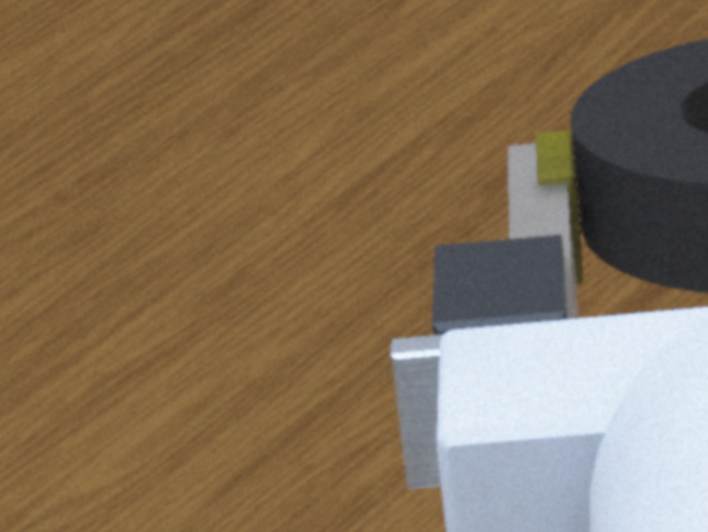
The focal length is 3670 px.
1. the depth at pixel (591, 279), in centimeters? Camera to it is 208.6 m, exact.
About 208.6 cm, going by the photo. Is 208.6 m a typo?
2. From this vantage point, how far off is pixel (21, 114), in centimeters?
223.1 cm
